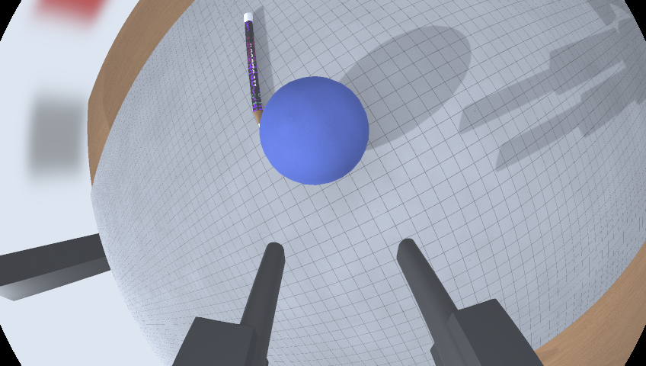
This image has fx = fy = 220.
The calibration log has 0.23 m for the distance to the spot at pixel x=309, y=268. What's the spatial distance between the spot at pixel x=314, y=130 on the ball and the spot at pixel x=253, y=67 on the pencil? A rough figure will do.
0.16 m

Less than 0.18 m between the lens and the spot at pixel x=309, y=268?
nope

